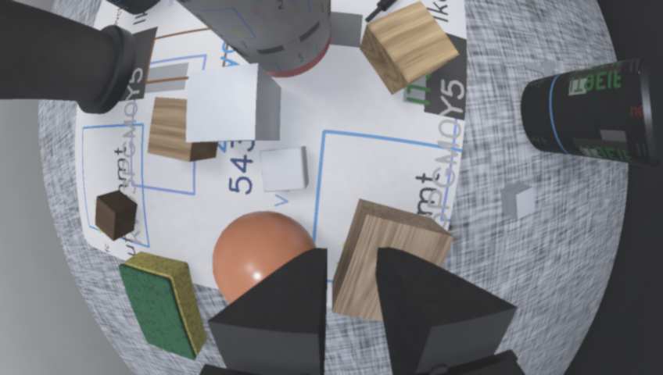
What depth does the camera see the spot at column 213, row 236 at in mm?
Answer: 175 mm
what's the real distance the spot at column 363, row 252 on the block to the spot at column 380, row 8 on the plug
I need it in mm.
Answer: 166 mm
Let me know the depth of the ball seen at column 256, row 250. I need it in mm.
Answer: 112 mm
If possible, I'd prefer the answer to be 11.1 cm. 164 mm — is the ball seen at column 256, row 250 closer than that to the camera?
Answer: yes
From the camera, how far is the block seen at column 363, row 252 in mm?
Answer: 134 mm
